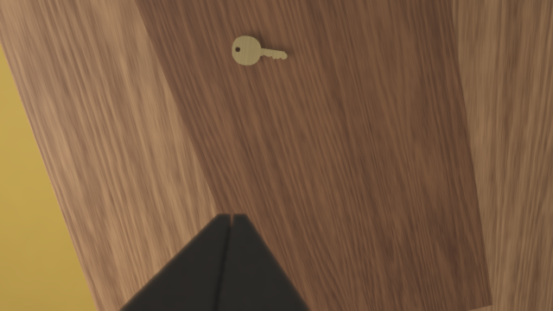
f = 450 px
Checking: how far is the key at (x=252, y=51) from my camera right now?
approx. 35.5 centimetres
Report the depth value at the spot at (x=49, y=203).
approx. 143.2 centimetres
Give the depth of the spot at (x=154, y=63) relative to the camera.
approx. 36.1 centimetres
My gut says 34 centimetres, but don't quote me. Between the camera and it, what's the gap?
approx. 36.1 centimetres
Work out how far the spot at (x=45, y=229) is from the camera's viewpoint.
approx. 146.8 centimetres
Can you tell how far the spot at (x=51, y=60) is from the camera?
approx. 35.9 centimetres
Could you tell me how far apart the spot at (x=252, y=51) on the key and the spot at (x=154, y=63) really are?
approx. 8 centimetres
